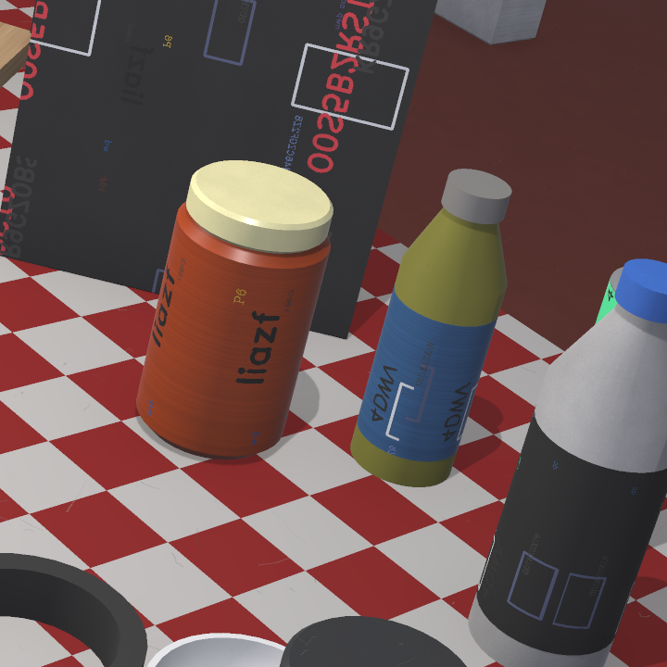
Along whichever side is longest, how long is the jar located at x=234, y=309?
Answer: Estimated 14 centimeters.
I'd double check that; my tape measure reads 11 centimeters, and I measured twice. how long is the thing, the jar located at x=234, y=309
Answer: It's 11 centimeters long.
